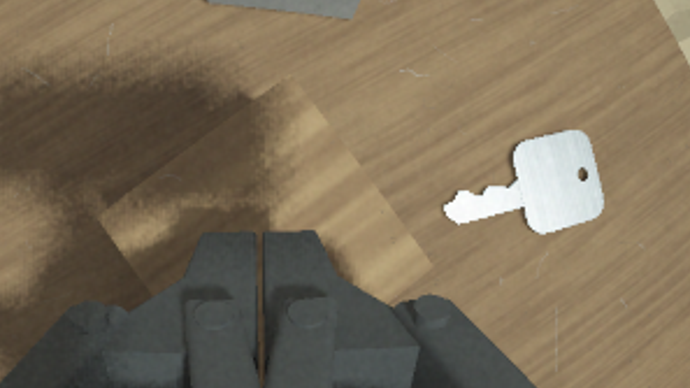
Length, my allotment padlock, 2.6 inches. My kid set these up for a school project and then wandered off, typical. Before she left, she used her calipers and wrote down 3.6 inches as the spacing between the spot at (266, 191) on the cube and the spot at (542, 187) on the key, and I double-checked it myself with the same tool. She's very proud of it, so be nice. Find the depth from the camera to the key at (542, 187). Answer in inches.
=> 6.9 inches
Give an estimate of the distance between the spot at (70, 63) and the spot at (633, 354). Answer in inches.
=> 7.5 inches
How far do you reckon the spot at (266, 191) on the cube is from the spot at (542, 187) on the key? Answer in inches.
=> 3.6 inches
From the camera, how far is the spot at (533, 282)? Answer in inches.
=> 6.9 inches
